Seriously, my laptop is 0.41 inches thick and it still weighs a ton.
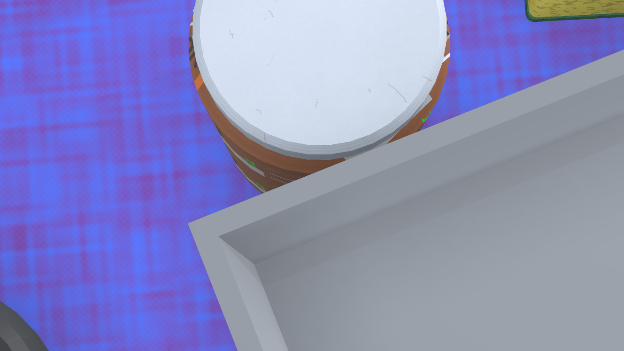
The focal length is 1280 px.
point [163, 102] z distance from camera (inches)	18
